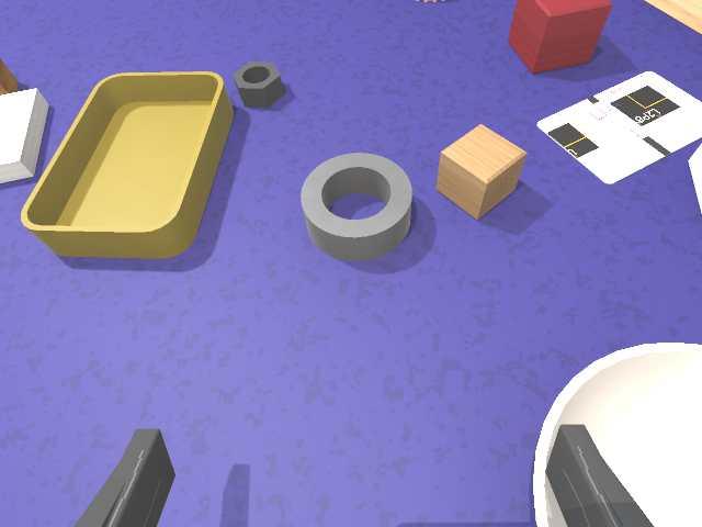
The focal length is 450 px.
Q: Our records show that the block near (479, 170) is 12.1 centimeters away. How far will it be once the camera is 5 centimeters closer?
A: That comes to 7.1 centimeters.
